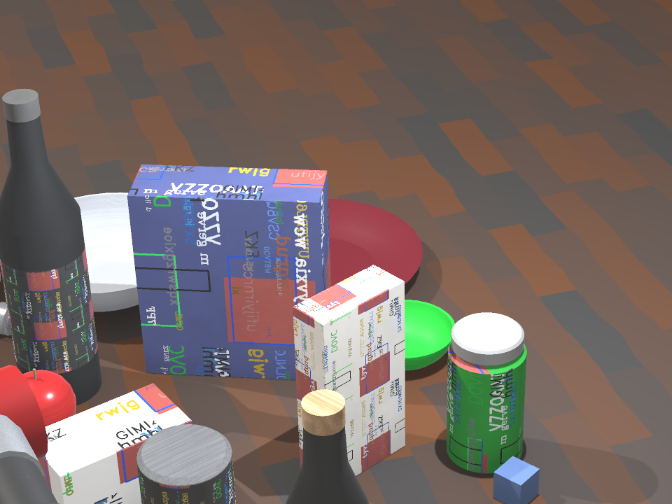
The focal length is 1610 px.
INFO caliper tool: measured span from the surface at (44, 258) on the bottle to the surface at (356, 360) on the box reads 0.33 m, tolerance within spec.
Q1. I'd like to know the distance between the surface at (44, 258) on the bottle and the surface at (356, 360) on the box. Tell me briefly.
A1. Straight line: 0.33 m.

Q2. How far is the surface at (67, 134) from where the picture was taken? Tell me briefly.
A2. That's 2.21 m.

